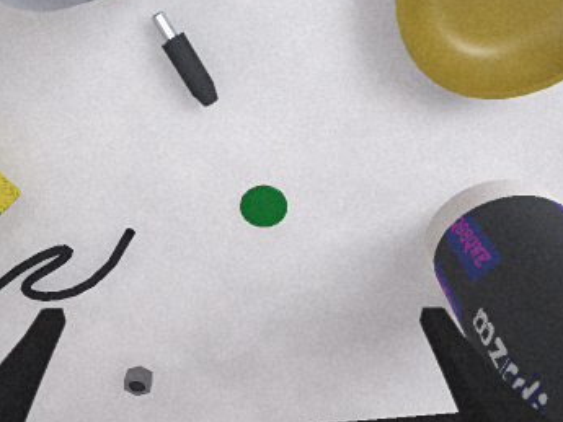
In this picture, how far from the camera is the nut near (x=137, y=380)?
0.272 meters
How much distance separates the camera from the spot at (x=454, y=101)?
0.194 meters
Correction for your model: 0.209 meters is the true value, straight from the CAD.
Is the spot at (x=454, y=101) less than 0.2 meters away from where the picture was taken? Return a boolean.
false
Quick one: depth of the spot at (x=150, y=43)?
0.19 meters
